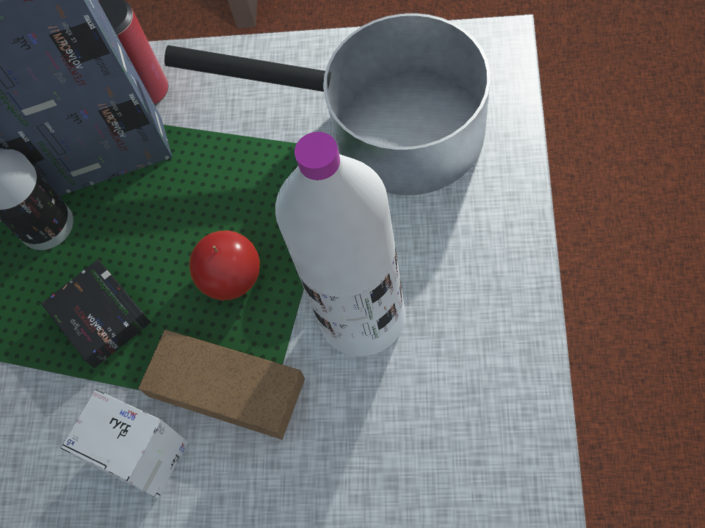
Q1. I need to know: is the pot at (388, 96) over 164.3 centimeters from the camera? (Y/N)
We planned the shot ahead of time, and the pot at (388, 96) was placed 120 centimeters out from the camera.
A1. N

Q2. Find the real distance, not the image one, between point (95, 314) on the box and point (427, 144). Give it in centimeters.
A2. I get 45.9 centimeters.

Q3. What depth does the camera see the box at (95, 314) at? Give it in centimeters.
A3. 107.4 centimeters.

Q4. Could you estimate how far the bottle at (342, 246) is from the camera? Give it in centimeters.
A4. The depth is 78.8 centimeters.

